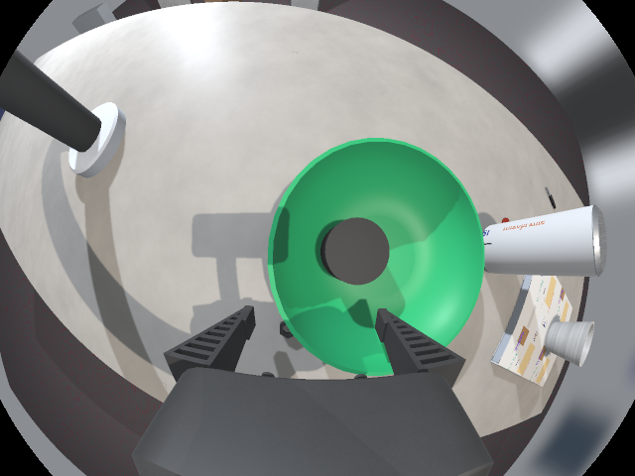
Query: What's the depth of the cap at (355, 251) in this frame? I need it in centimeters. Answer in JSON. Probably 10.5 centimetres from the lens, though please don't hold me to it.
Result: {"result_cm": 14.3}
